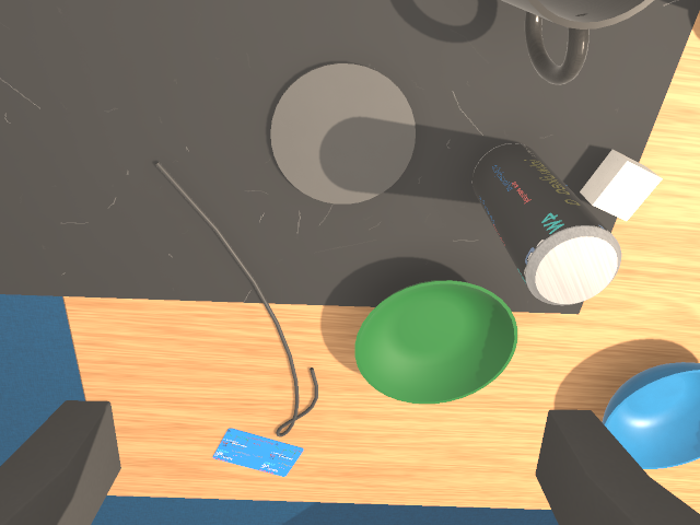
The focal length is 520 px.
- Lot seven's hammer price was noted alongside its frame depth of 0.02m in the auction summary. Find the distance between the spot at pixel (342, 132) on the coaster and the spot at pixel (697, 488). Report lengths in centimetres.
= 62.7
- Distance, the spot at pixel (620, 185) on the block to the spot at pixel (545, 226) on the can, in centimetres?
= 13.7
